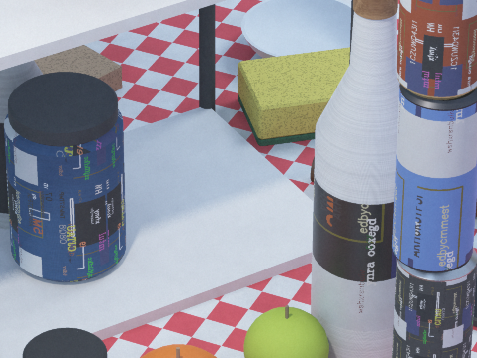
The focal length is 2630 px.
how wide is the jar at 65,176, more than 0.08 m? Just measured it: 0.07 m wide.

no

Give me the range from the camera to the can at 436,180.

around 1.36 m

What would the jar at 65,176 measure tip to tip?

around 0.13 m

